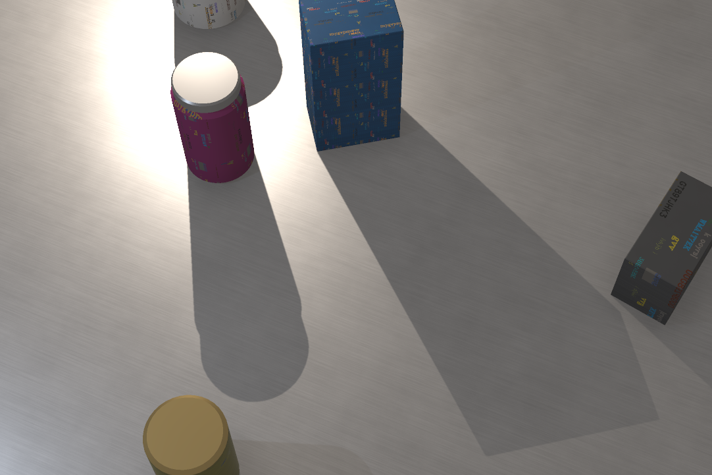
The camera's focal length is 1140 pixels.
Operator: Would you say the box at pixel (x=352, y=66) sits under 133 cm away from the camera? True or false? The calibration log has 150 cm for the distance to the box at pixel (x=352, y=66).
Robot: false
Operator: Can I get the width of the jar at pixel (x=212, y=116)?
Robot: roughly 9 cm
